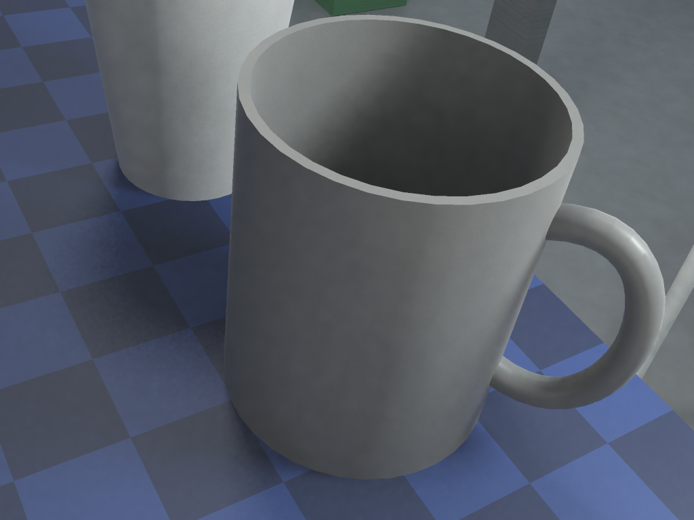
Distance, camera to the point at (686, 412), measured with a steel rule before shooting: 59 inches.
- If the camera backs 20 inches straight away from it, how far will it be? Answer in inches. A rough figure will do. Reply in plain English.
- It works out to 79 inches.
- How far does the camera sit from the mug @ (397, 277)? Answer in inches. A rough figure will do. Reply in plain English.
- The depth is 8 inches.
